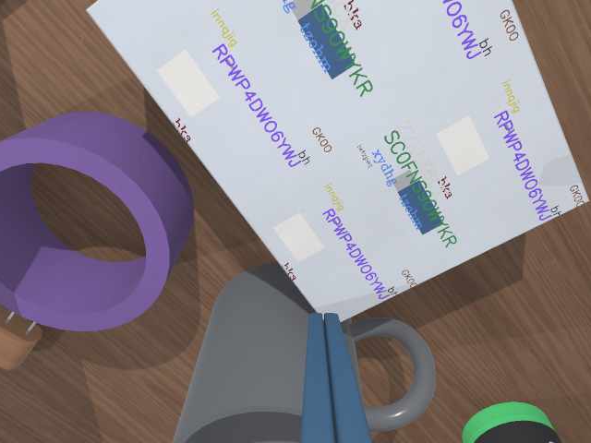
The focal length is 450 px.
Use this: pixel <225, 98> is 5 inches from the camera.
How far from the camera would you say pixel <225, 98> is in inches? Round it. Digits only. 5
